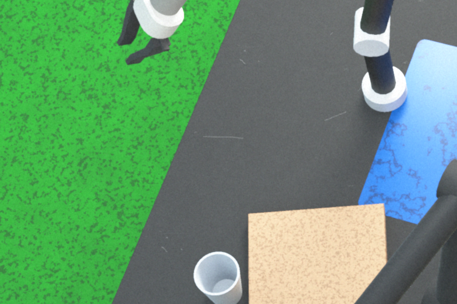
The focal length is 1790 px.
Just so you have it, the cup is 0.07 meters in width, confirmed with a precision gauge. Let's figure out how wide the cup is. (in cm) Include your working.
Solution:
True size = 7.0 cm (your figure)
No estimate is needed, so the answer is 7.0 cm.
